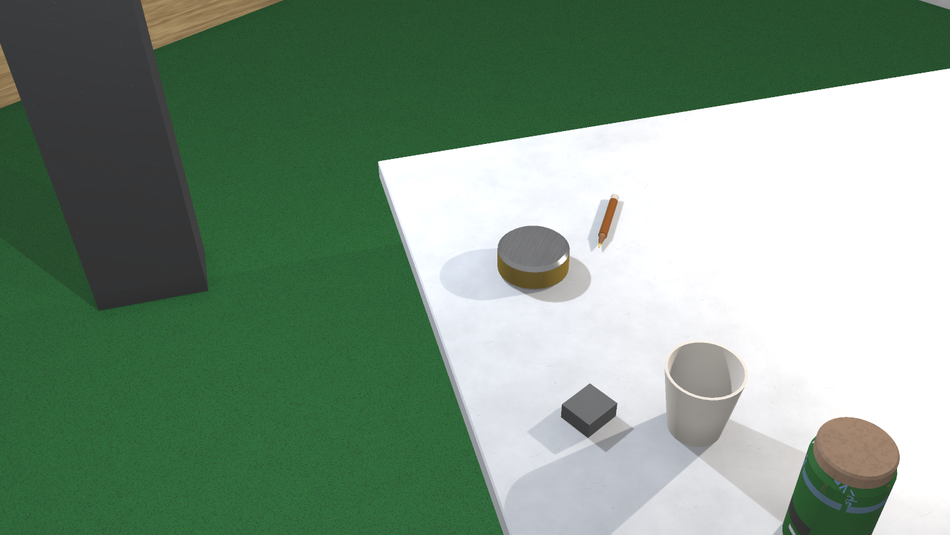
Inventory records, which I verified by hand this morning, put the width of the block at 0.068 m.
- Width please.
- 0.068 m
